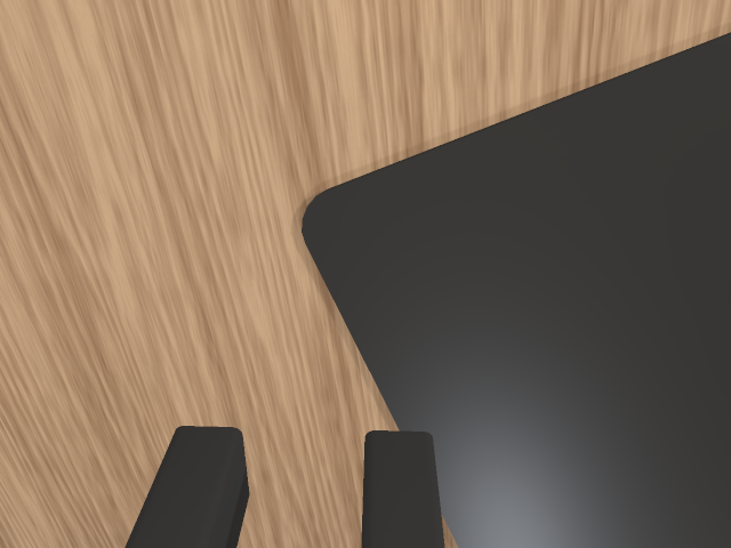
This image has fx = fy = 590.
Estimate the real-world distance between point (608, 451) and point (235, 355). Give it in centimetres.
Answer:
11.3cm.
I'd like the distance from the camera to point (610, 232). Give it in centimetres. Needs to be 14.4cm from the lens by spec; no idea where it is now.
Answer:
14.3cm.
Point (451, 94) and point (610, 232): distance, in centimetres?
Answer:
5.1cm.
